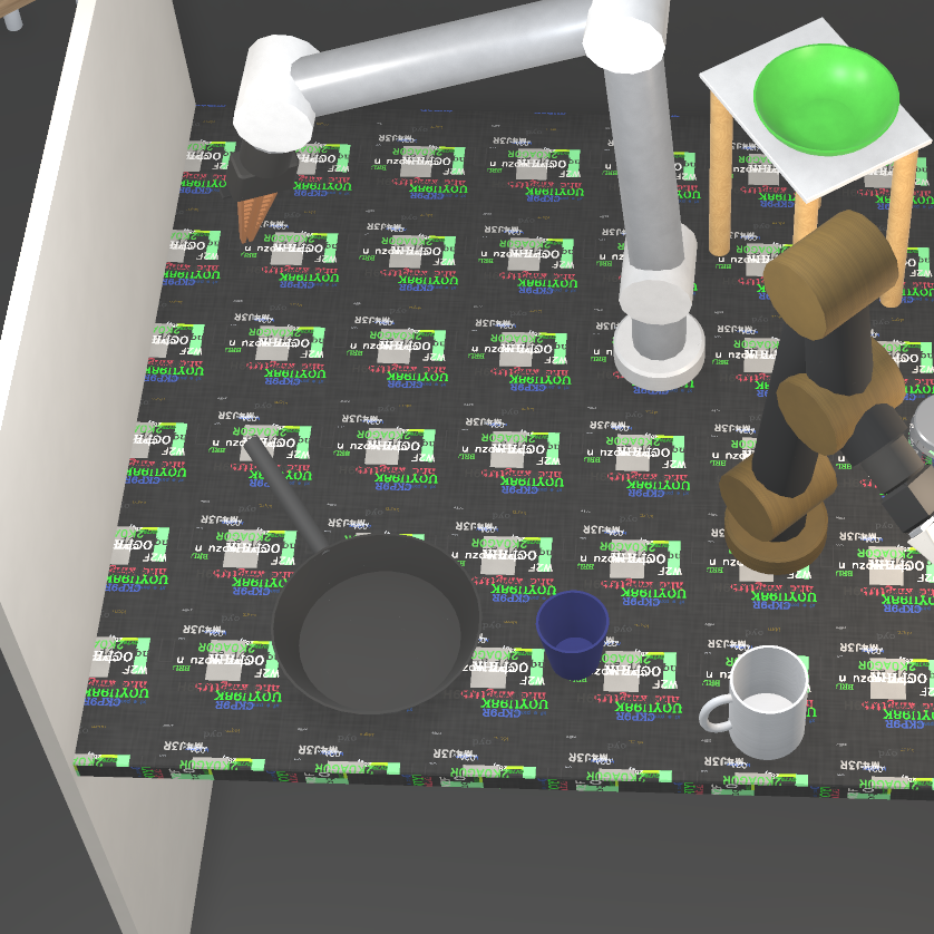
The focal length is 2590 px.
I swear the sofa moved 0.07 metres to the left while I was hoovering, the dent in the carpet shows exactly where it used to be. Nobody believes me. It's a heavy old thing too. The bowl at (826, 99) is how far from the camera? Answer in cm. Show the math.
Physical size: about 16.7 cm
Opposite edges: (753, 99), (898, 99)
Size in the image = 898 - 753 = 145 px
Distance from the camera = focal length * physical size / size in the image = 2590 * 16.7 / 145 = 298.3 cm
